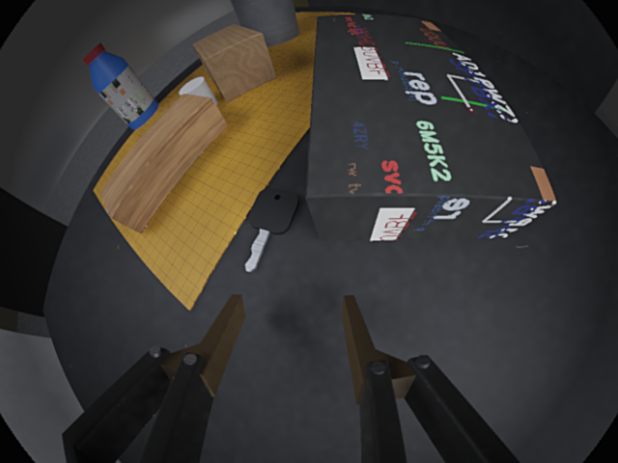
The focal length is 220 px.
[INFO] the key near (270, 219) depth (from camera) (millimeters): 131
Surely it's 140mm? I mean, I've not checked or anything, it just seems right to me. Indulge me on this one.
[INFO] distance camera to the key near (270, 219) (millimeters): 131
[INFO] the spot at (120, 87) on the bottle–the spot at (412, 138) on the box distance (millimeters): 312
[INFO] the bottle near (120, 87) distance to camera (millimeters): 158
